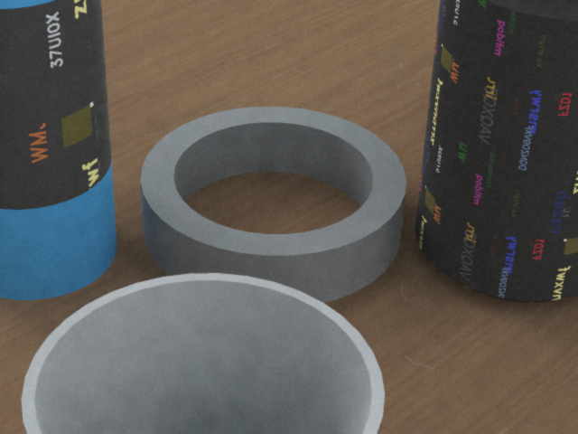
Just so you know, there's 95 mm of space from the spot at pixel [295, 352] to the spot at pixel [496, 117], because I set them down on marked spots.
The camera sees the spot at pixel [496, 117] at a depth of 312 mm.
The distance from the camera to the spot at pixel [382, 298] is 346 mm.
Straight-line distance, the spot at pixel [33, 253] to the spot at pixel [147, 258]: 38 mm.
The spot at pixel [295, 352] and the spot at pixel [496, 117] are 95 mm apart.
